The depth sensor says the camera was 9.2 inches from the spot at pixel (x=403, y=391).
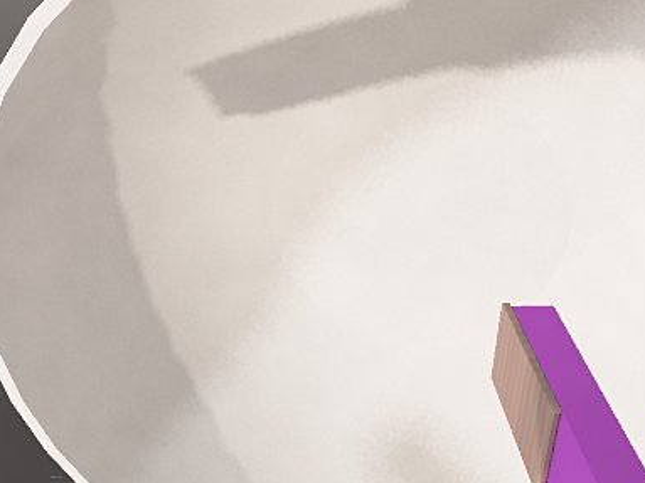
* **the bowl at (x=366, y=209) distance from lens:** 8.2 inches
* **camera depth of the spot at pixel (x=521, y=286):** 8.4 inches
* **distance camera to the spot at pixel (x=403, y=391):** 9.2 inches
